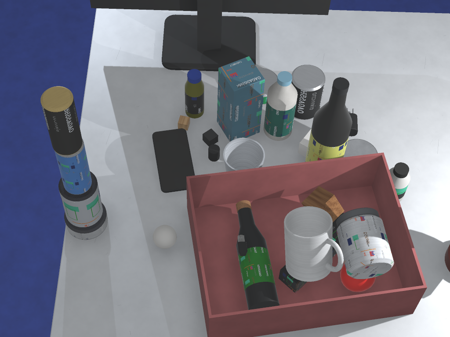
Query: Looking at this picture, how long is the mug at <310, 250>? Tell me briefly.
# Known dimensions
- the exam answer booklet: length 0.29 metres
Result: Estimated 0.14 metres.
